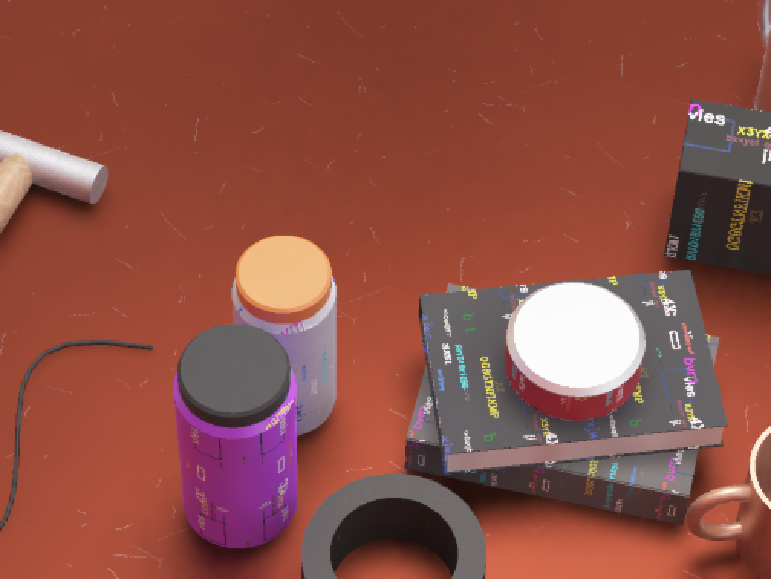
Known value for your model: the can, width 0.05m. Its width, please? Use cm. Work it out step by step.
Actual size: about 5.0 cm (from the question)
There's nothing to calculate: the width is 5.0 cm.
